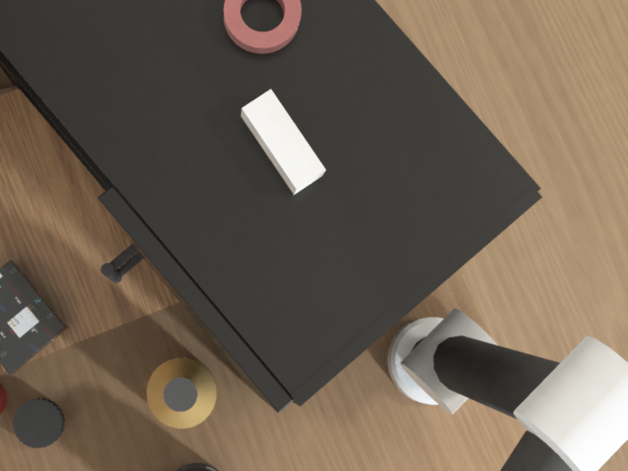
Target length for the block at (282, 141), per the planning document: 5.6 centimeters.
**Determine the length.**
7 centimeters

